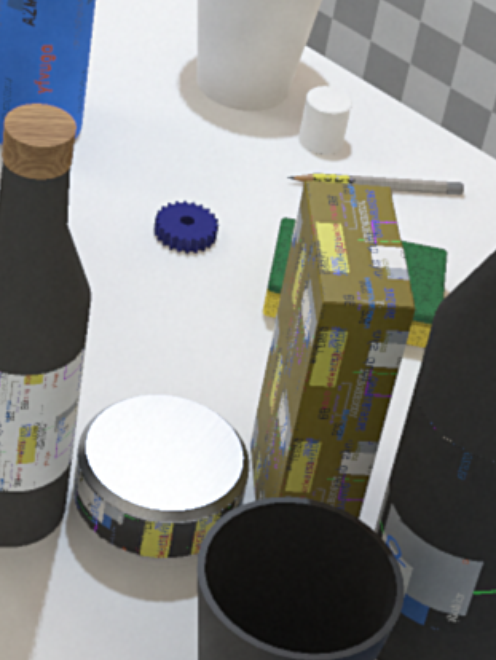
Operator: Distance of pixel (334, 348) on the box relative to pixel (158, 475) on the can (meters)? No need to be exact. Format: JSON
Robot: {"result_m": 0.13}
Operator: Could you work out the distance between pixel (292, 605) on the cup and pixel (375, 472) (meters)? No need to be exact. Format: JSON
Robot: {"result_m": 0.14}
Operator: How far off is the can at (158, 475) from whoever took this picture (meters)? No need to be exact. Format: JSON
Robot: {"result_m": 0.91}
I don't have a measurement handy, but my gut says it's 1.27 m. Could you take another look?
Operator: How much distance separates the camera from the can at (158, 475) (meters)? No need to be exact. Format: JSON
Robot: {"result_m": 0.91}
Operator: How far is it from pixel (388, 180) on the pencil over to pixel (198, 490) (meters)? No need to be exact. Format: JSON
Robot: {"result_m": 0.32}
